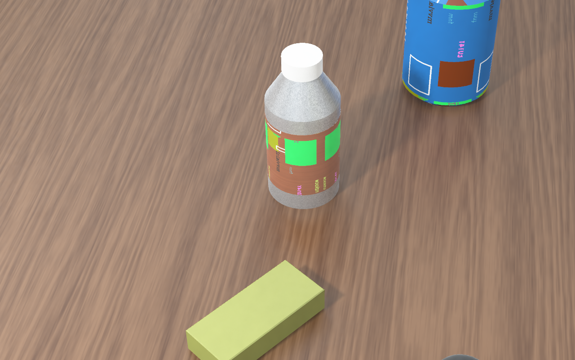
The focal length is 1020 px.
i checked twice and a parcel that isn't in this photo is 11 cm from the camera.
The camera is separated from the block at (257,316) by 69 cm.
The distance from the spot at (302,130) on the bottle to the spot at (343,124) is 13 cm.
